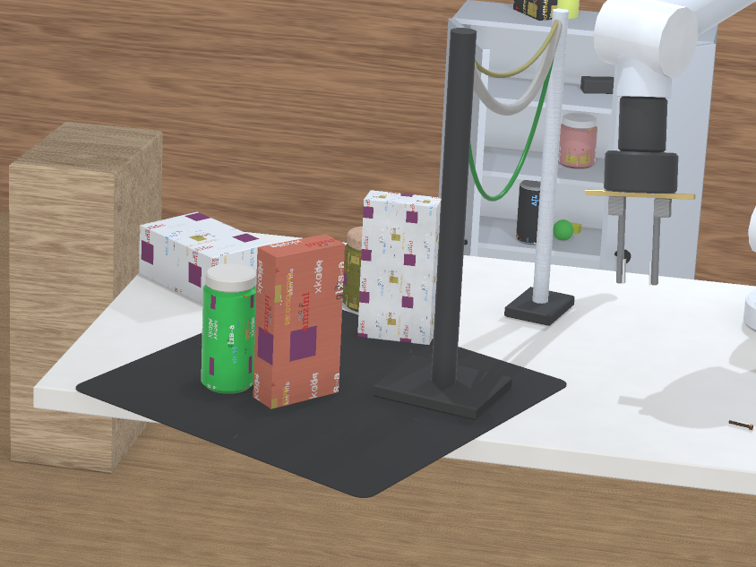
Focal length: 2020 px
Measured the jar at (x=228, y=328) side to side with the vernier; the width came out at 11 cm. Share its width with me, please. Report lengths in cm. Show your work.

Physical span ≈ 11.0 cm (your figure)
No estimate is needed, so the answer is 11.0 cm.
